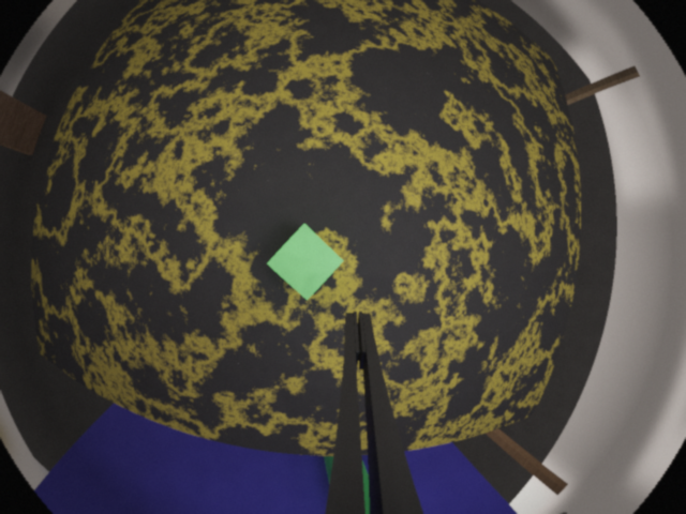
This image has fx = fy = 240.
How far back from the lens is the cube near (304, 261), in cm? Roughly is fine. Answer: 19 cm.
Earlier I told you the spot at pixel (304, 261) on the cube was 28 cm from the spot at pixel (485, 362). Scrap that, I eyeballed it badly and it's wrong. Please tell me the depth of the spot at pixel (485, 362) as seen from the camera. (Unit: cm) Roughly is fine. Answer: 29 cm.
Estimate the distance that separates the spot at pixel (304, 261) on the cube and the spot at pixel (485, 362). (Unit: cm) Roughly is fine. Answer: 30 cm.
